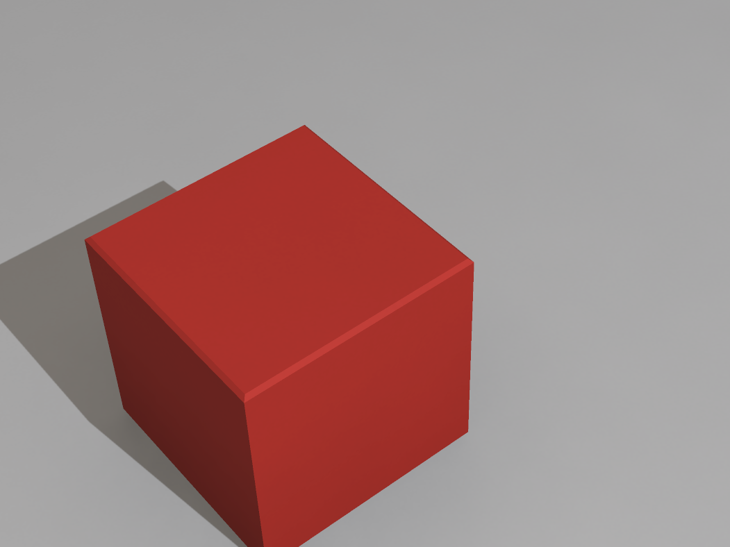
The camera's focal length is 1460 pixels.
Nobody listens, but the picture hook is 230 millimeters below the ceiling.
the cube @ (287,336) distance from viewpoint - 255 millimeters.
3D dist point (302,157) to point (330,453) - 59 millimeters.
